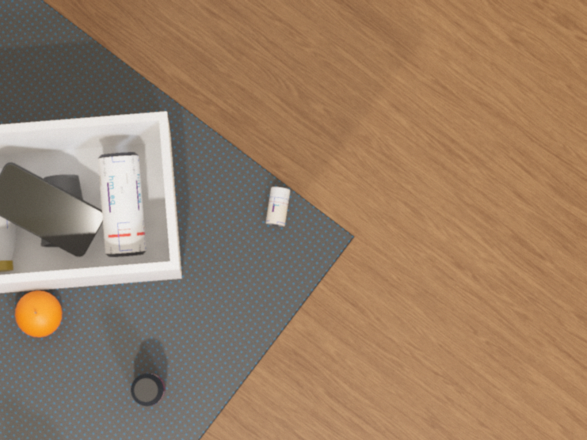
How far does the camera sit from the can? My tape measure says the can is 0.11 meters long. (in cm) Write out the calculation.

True size = 11.0 cm (your figure)
Edge pixels: (117, 152), (126, 256)
Size in pixels = sqrt((126 - 117)^2 + (256 - 152)^2) = 104 px
Focal length ≈ 1430 px
Distance = focal length * true size / size in pixels = 1430 * 11.0 / 104 = 151.2 cm
